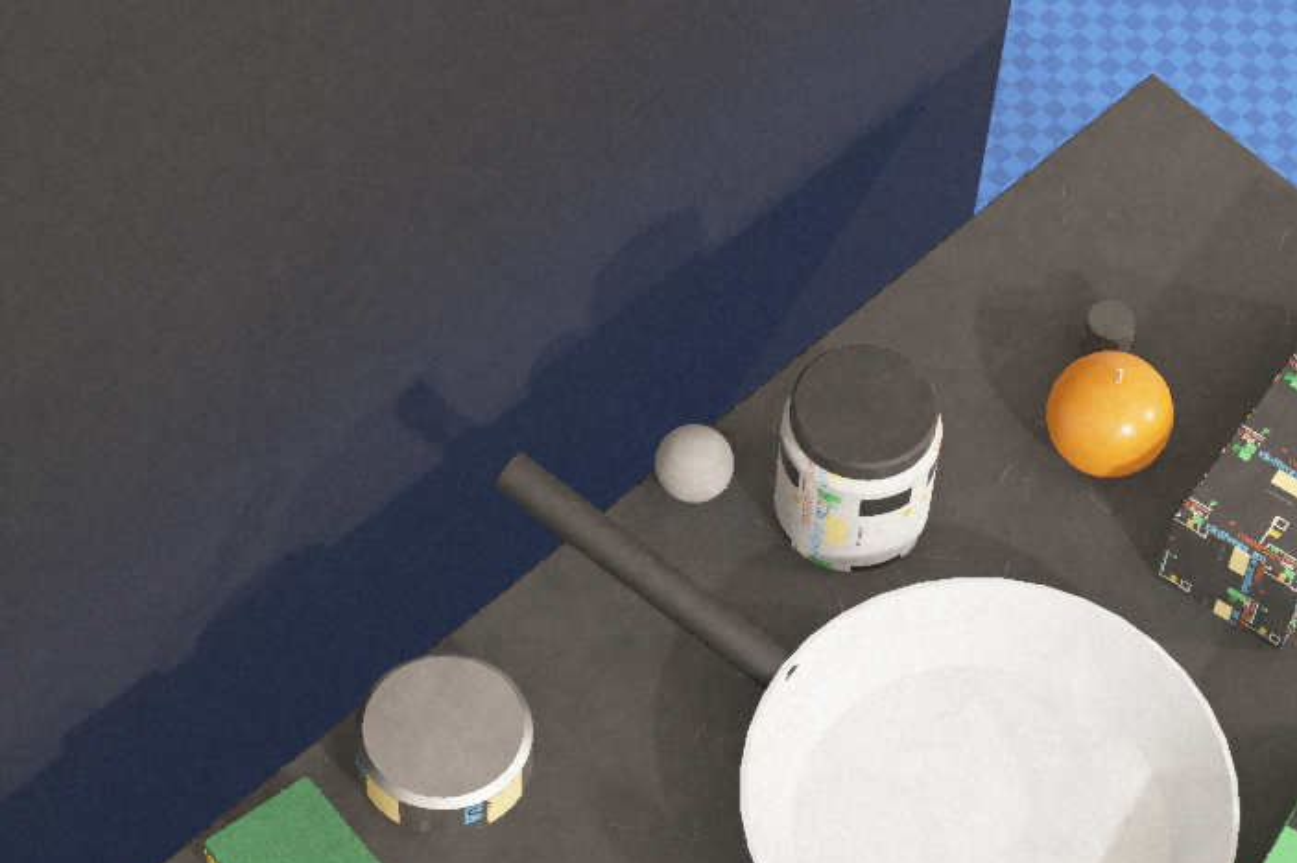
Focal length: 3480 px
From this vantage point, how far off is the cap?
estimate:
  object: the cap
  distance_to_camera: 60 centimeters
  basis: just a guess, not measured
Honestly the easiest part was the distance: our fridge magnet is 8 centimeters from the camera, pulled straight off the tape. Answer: About 182 centimeters.
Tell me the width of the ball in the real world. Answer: Approximately 4 centimeters.
